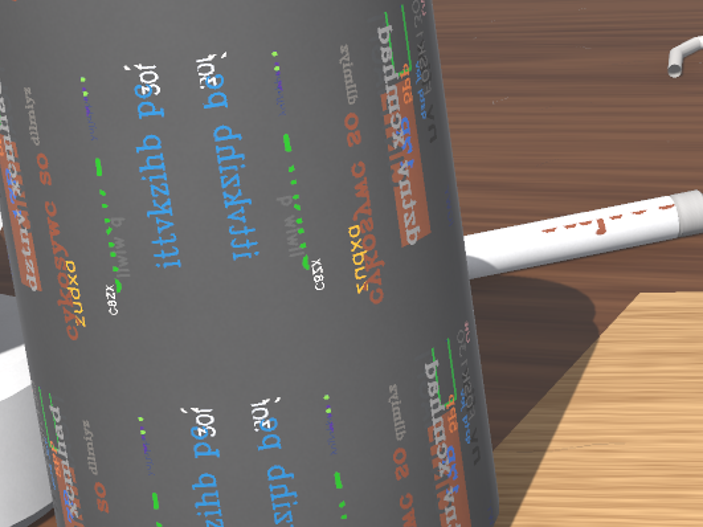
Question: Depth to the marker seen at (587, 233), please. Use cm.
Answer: 71.6

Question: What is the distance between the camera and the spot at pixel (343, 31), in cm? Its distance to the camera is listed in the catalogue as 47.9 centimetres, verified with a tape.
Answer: 47.9

